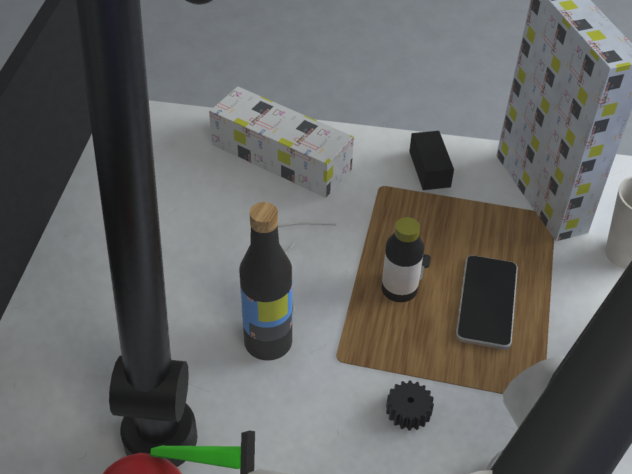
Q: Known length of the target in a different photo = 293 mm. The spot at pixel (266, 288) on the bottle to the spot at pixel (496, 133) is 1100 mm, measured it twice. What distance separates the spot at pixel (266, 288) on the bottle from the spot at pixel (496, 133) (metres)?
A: I'll go with the given 1.1m.
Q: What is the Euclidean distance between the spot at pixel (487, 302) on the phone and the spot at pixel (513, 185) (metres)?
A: I get 0.178m.
